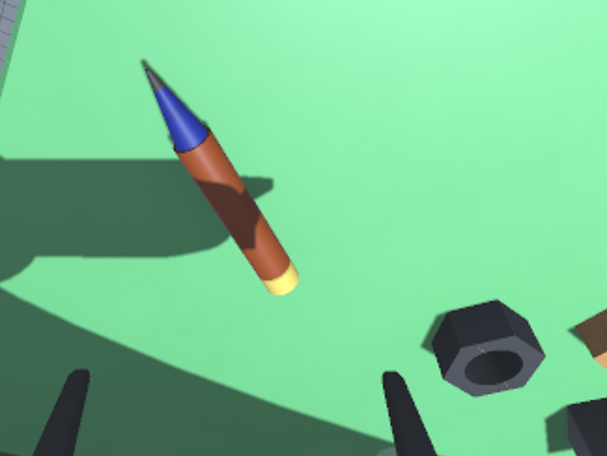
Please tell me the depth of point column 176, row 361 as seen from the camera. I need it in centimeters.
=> about 24.5 centimeters
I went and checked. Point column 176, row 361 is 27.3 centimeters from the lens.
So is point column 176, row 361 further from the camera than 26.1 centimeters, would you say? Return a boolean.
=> true
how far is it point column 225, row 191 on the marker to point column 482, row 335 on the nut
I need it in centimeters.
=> about 12.4 centimeters
